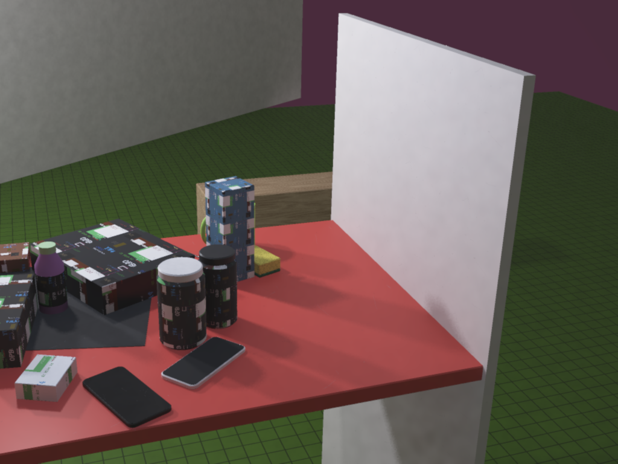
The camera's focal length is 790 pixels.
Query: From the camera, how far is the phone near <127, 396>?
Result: About 120.9 cm
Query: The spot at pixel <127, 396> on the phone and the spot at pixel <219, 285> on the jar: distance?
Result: About 26.7 cm
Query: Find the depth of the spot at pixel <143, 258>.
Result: About 155.6 cm
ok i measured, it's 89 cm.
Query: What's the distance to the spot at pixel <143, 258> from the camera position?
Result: 89 cm
